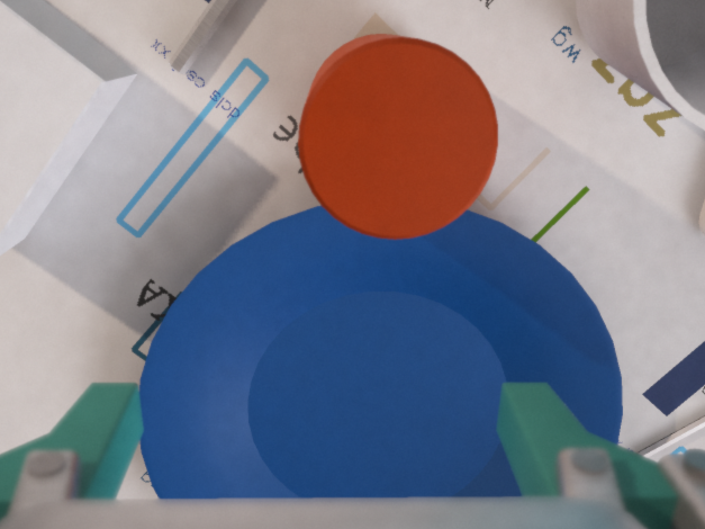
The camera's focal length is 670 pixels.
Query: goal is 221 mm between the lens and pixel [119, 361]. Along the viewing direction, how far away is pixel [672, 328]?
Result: ~283 mm
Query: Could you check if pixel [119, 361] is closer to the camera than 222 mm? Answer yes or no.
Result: no
